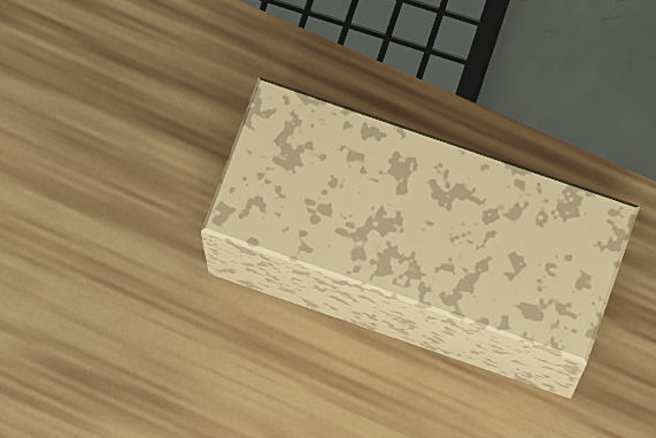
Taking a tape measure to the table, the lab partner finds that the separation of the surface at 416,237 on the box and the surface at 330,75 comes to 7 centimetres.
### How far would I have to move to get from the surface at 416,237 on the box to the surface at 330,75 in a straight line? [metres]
0.07 metres

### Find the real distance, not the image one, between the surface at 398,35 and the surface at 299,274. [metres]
0.716 metres

